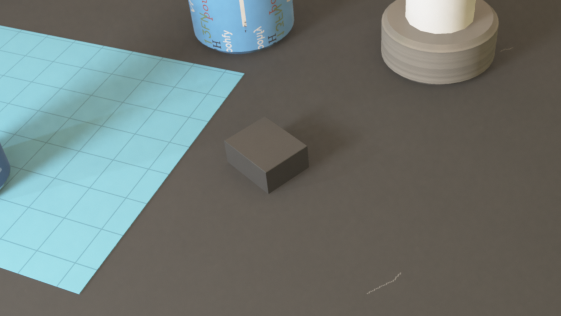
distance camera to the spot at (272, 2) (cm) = 56.5
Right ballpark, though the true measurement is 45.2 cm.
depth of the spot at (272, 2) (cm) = 45.2
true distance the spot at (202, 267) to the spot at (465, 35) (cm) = 19.8
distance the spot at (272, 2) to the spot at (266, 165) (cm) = 12.6
